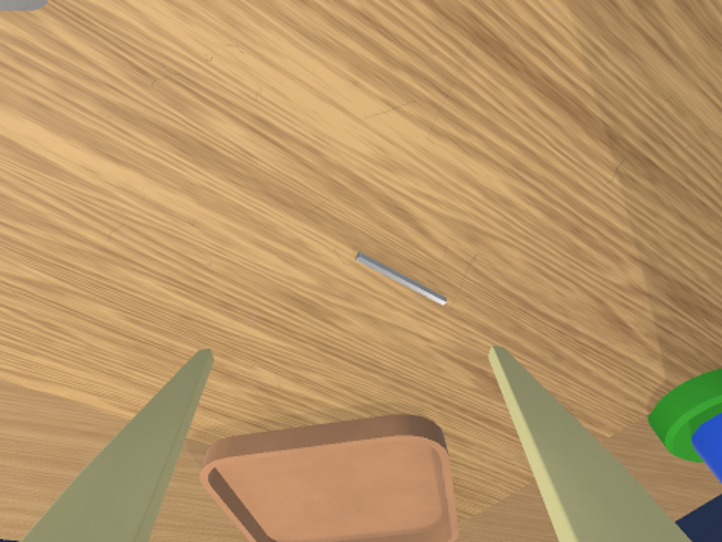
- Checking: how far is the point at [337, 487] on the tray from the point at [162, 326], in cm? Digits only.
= 22
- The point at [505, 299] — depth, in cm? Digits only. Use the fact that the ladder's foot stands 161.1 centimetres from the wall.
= 23
